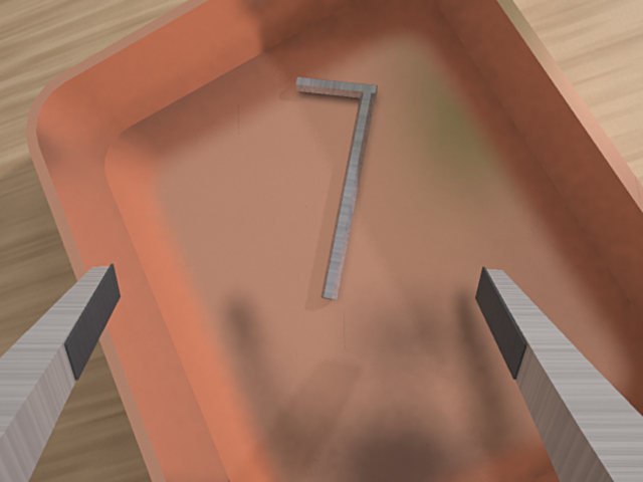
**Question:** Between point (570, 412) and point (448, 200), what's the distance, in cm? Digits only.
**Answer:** 8.9

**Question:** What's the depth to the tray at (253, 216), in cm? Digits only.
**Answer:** 17.5

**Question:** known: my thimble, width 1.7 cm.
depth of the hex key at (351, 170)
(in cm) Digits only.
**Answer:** 16.8

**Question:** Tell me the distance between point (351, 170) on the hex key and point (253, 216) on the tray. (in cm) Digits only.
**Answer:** 3.8

